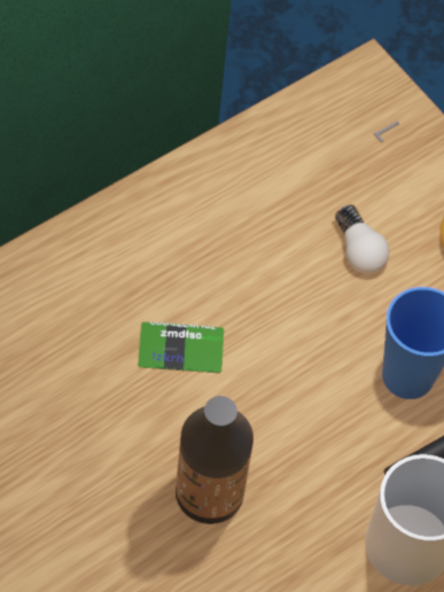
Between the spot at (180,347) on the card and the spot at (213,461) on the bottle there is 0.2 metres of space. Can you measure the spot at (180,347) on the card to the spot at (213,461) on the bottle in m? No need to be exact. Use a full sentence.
The spot at (180,347) on the card and the spot at (213,461) on the bottle are 0.2 metres apart.

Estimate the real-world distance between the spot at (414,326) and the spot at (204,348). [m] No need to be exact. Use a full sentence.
As the crow flies, the spot at (414,326) to the spot at (204,348) is 0.2 metres.

